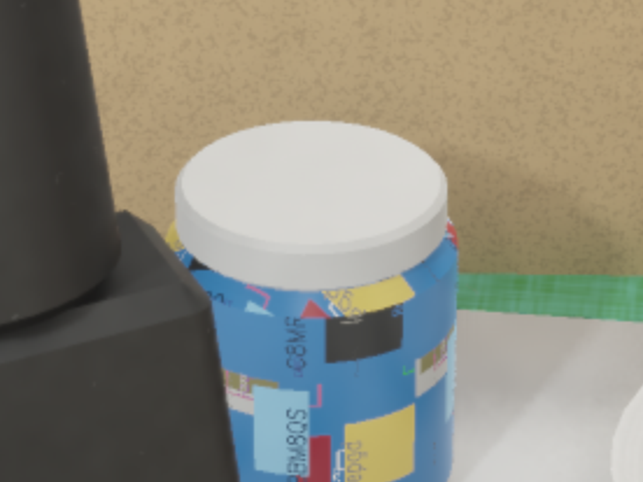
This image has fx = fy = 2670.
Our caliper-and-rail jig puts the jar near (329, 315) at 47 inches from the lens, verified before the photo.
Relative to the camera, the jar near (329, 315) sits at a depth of 47 inches.
